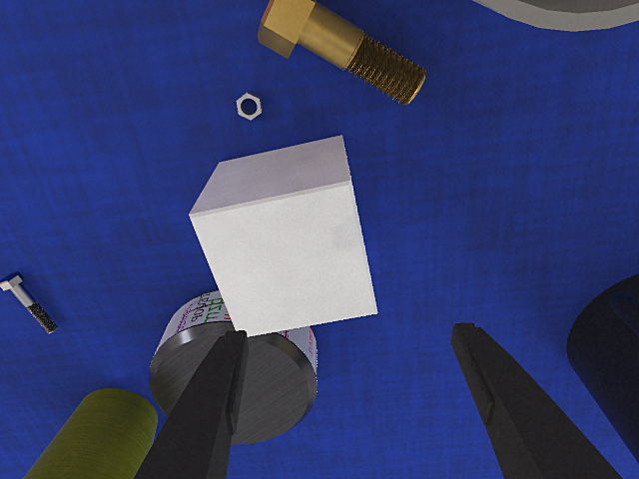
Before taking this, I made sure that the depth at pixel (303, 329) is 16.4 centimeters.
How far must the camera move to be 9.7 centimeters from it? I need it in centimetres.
6.7 centimeters
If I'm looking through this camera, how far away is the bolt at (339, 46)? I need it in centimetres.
11.4 centimeters
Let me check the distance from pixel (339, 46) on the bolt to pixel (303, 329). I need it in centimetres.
9.8 centimeters
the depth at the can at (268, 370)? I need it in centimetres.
15.4 centimeters
